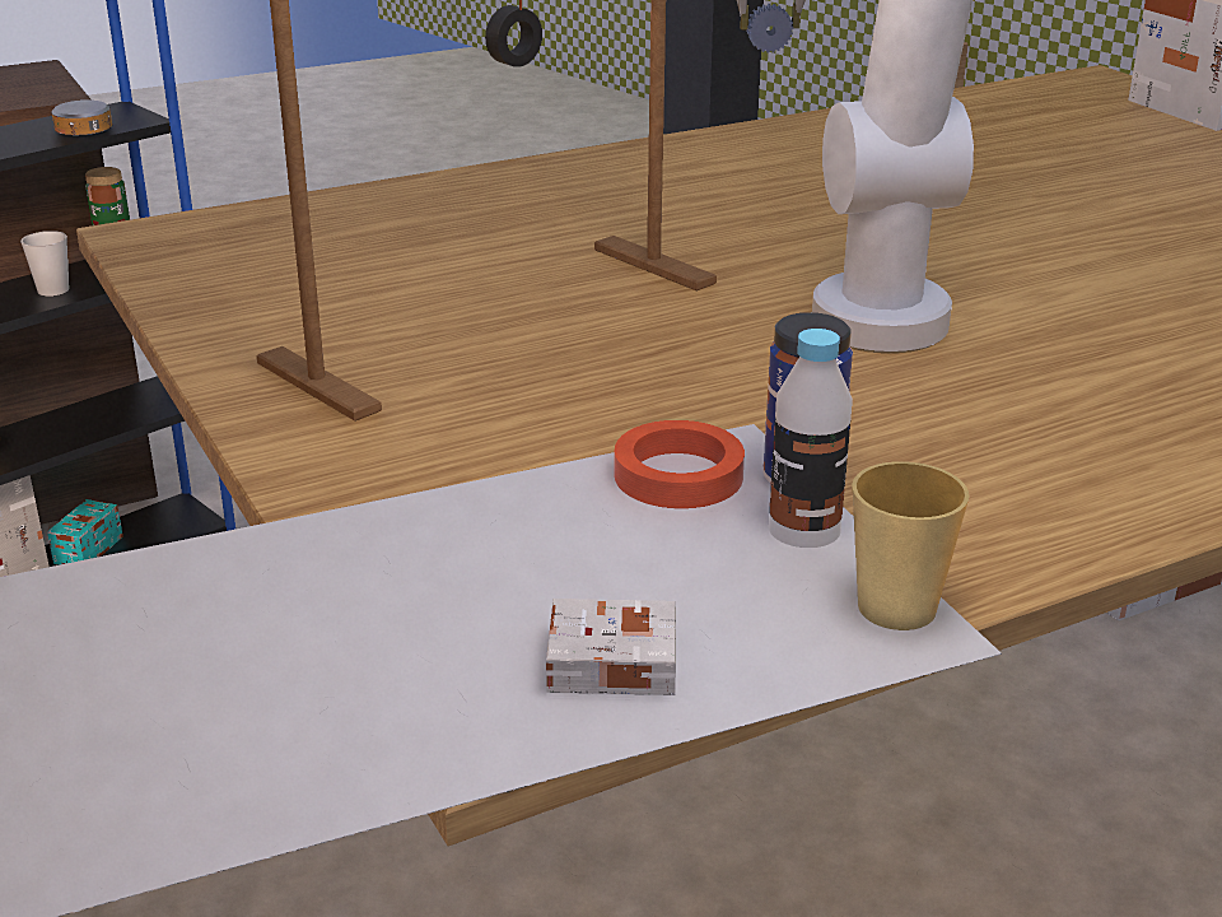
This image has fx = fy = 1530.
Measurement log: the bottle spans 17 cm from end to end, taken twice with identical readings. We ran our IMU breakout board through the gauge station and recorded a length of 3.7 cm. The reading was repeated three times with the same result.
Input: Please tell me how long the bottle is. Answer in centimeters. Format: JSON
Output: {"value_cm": 17}
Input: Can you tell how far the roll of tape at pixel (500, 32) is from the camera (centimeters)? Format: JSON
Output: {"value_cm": 141}
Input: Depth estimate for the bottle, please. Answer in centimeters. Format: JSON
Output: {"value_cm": 113}
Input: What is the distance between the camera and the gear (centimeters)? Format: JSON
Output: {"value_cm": 183}
